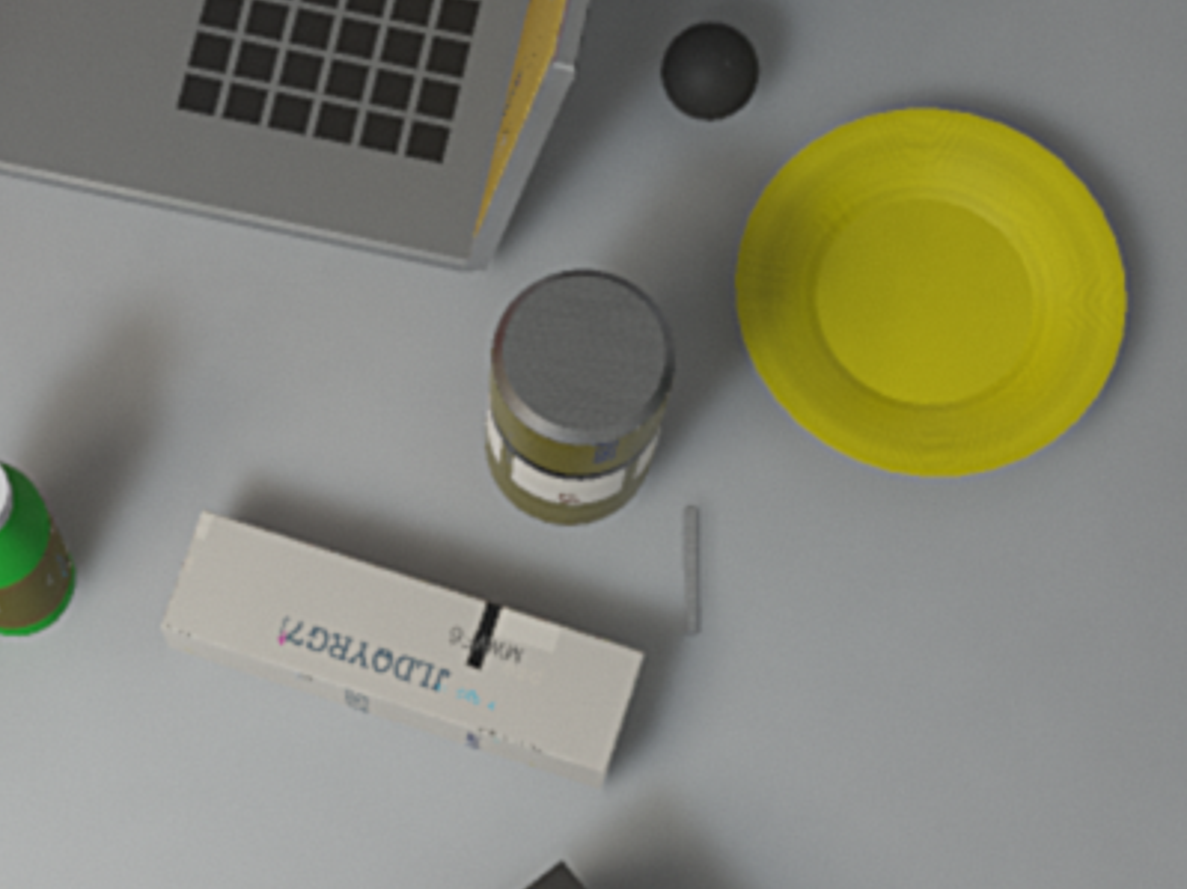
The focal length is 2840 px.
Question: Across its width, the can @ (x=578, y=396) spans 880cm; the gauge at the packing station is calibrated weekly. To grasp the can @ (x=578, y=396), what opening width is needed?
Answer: Roughly 6.2cm. The 880cm figure must have the wrong number or unit.

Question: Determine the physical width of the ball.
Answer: 3.8cm.

